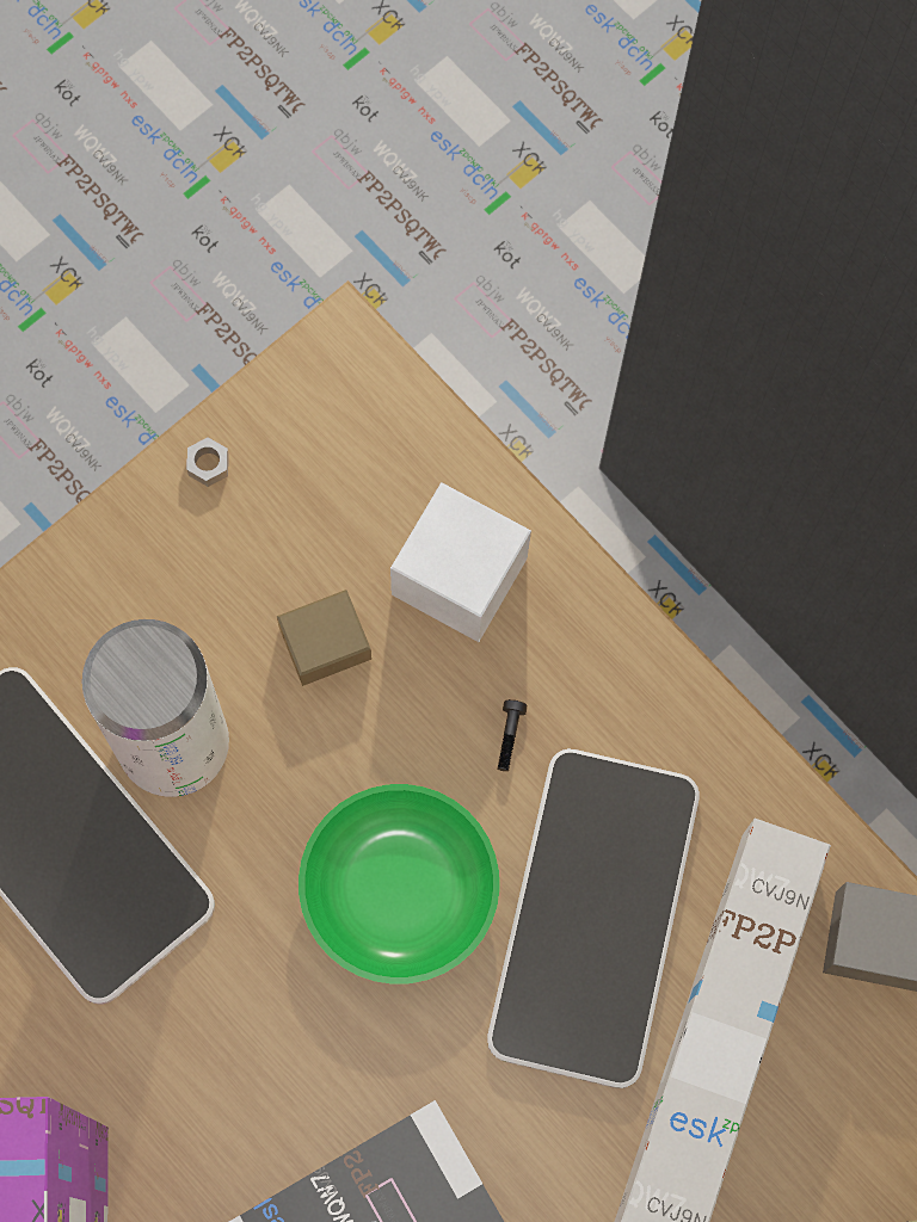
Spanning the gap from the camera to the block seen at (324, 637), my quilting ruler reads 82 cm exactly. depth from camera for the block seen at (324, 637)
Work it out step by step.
Depth = 82.0 cm, as given
Answer: 82.0 cm
